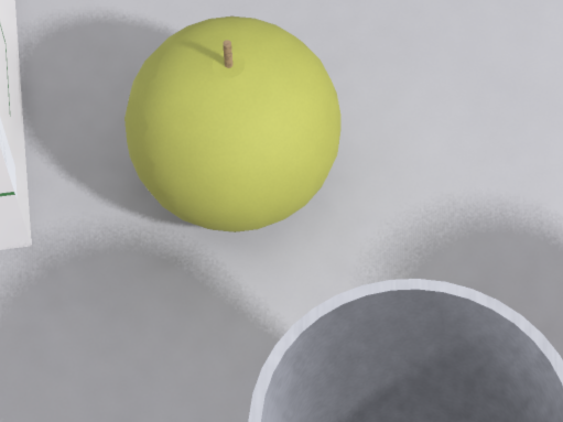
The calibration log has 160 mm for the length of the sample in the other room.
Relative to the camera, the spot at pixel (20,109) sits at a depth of 510 mm.
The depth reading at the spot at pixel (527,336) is 371 mm.
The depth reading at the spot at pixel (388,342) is 395 mm.
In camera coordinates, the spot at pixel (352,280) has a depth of 481 mm.
